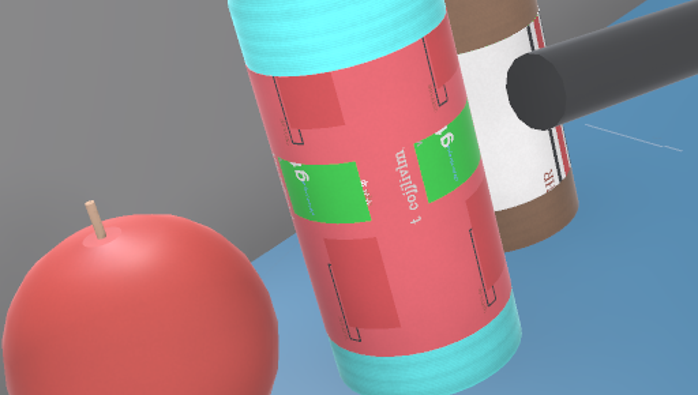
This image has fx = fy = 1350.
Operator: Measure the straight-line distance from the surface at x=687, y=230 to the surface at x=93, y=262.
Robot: Just about 0.184 m.
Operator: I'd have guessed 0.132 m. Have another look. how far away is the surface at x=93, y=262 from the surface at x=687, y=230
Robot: Looks like 0.184 m.
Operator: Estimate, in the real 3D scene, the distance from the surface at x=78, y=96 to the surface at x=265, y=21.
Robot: Approximately 0.106 m.
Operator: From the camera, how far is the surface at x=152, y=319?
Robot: Its depth is about 0.329 m.
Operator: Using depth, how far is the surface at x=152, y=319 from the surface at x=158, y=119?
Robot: It's about 0.121 m.
